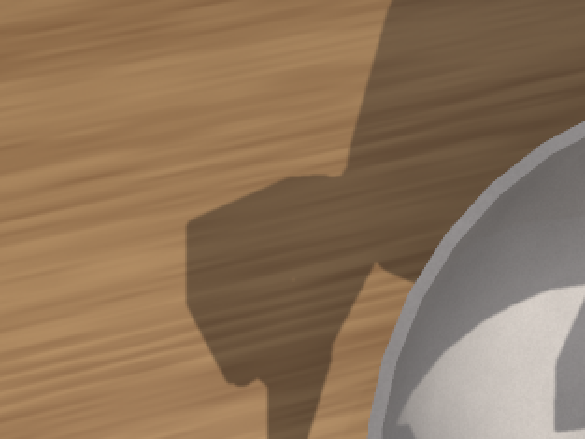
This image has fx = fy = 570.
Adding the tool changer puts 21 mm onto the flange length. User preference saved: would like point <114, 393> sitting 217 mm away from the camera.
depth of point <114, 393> 163 mm.
